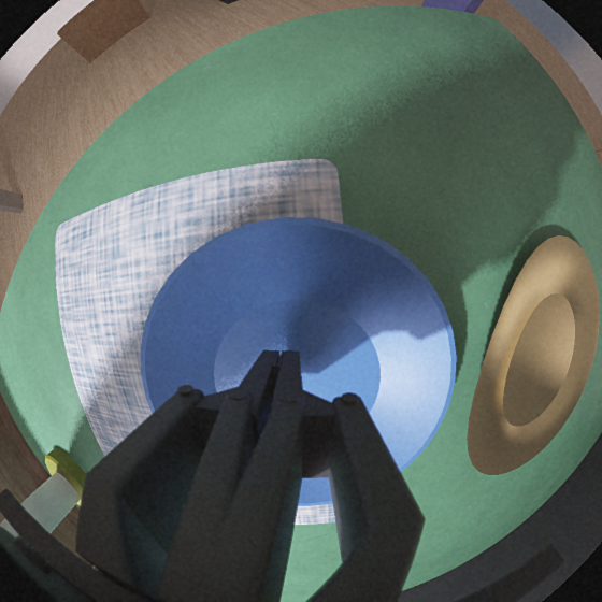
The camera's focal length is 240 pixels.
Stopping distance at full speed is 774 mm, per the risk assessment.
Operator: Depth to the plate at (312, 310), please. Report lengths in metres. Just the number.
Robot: 0.111
